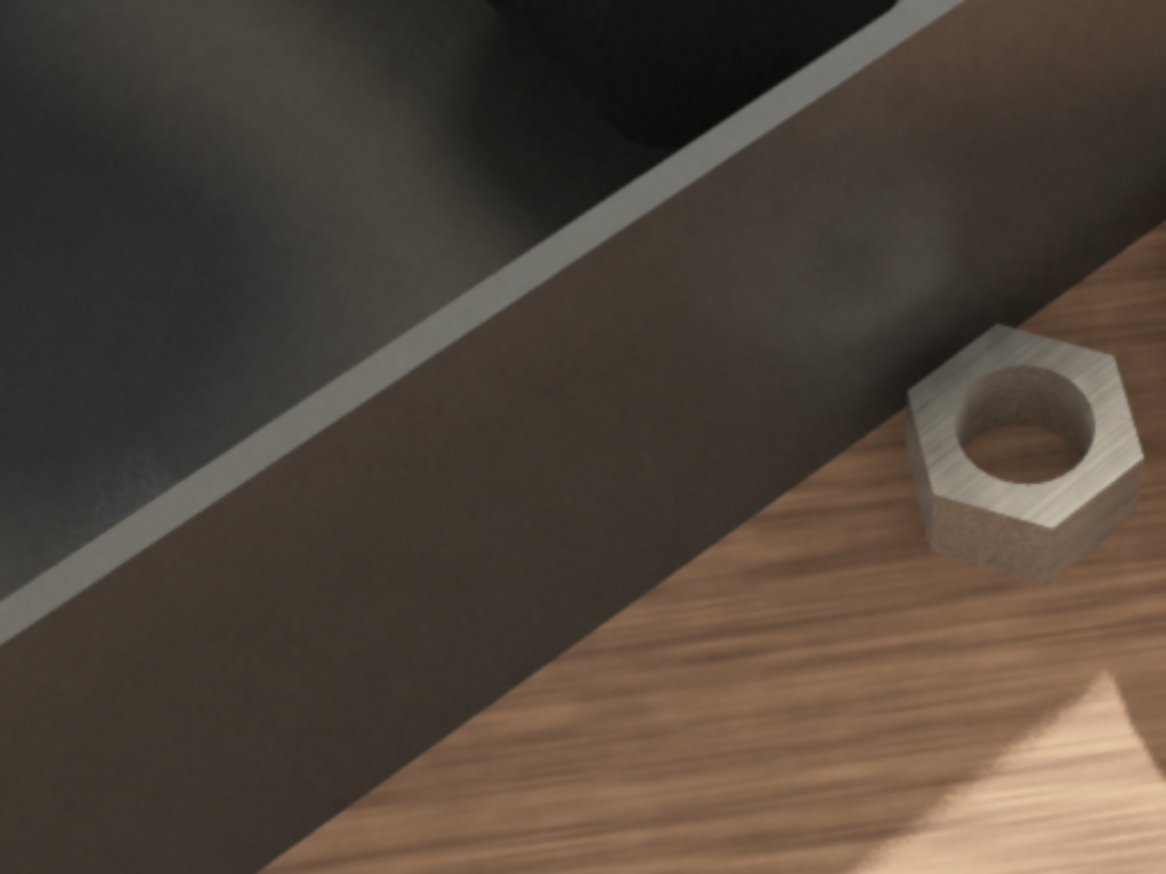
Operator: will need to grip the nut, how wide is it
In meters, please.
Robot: 0.028 metres.
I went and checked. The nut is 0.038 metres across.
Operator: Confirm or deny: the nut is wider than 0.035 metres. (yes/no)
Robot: Yes.
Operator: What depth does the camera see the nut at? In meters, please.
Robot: 0.598 metres.
